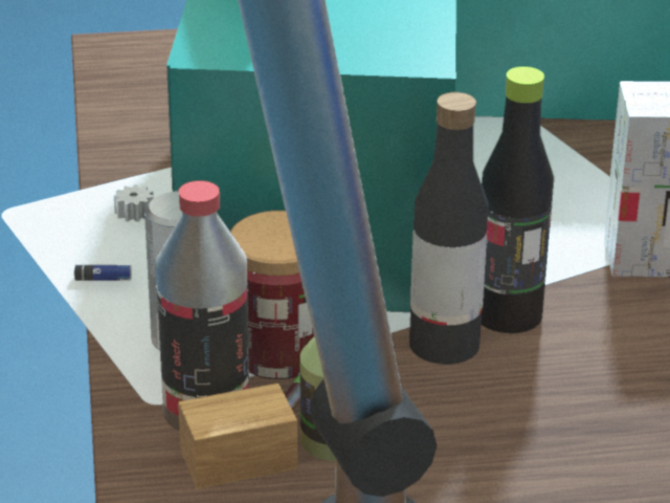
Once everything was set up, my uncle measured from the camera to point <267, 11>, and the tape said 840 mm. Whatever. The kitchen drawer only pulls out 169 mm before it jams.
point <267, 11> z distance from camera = 840 mm
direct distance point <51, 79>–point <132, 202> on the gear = 1690 mm
